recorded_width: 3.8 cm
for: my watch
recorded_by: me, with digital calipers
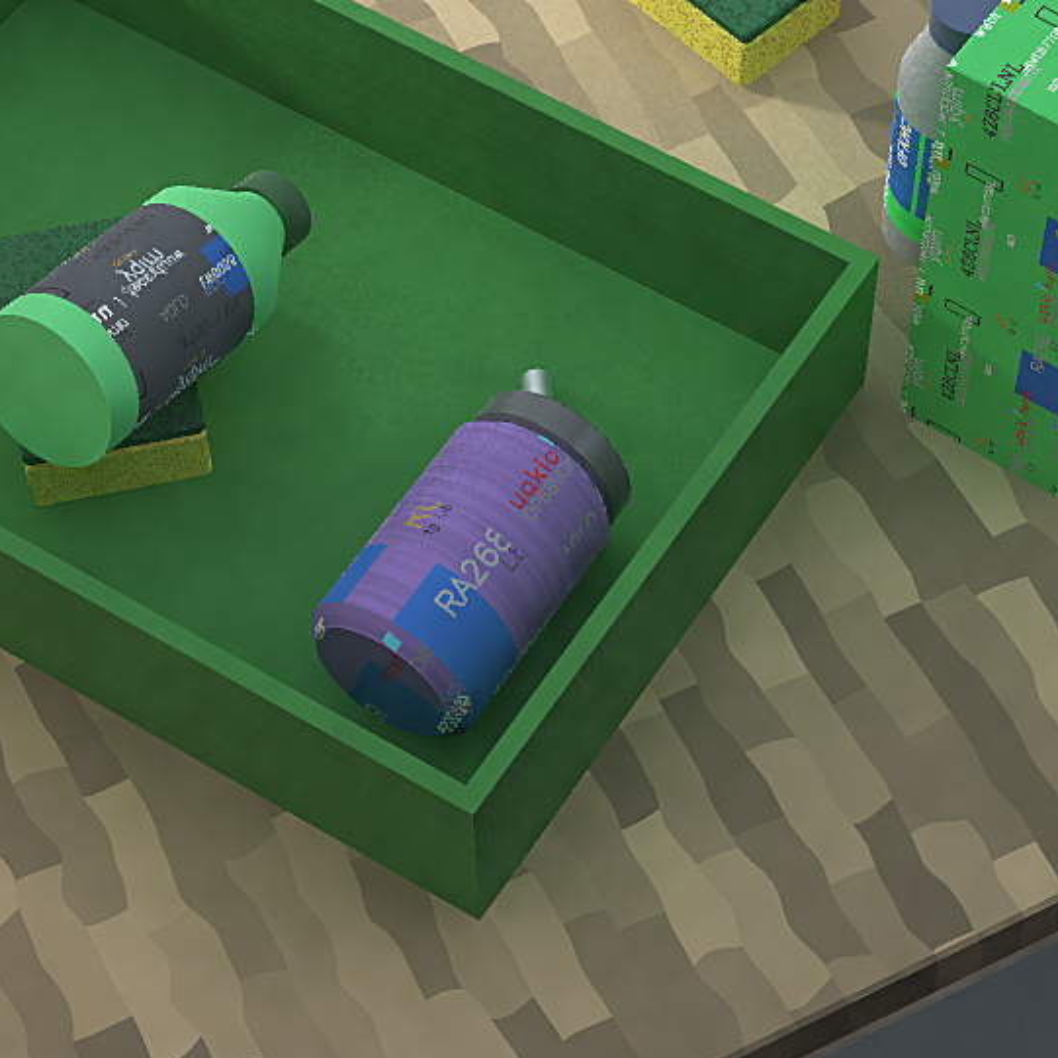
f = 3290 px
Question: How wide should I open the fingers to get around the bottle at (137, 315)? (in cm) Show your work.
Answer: Distance from the camera ≈ 112.2 cm
Edge pixels: (97, 238), (202, 375)
Size in pixels = √((202 - 97)² + (375 - 238)²) = 173 px
Real size = distance from the camera × size in pixels / focal length = 112.2 × 173 / 3290 = 5.9 cm
